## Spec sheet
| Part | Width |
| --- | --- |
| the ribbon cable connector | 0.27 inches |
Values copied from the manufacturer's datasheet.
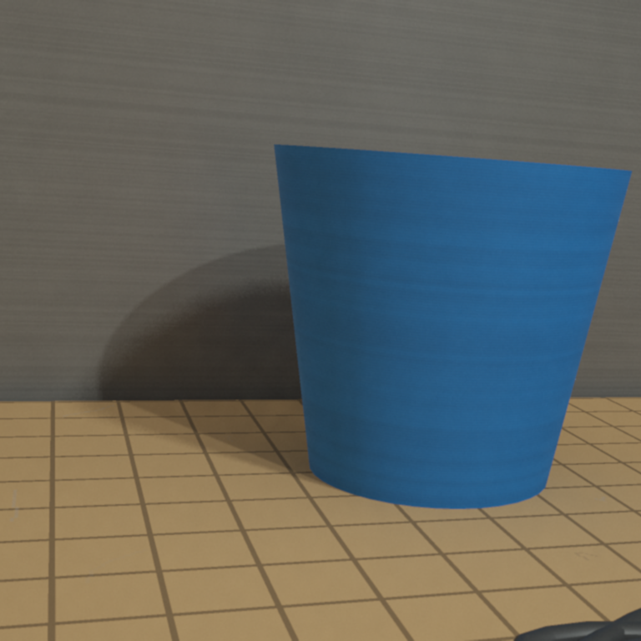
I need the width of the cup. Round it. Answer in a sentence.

In reality, the cup is 3 inches wide.

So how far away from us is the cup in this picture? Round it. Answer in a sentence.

Along the camera's viewing axis, the cup is 9 inches out.

